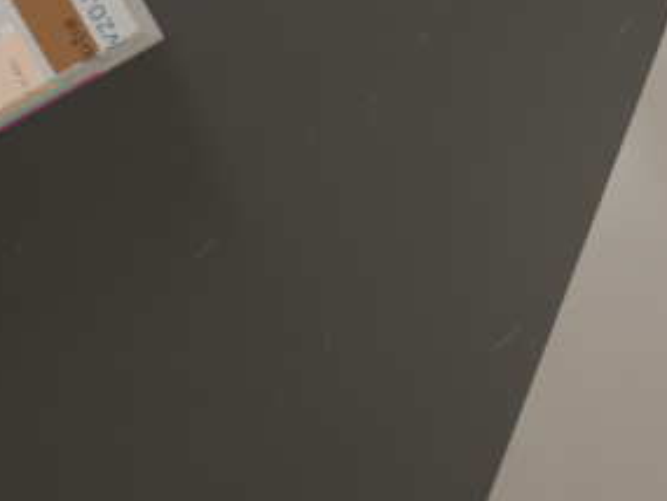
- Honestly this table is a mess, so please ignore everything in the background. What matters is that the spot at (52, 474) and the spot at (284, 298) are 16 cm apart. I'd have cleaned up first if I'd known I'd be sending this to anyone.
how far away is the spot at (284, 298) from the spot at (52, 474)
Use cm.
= 16
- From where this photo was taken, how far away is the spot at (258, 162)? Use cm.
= 40
